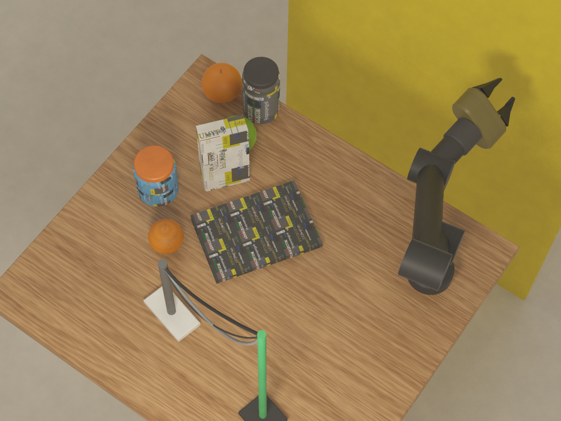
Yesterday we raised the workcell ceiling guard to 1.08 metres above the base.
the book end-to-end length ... 0.22 metres
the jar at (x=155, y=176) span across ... 0.08 metres
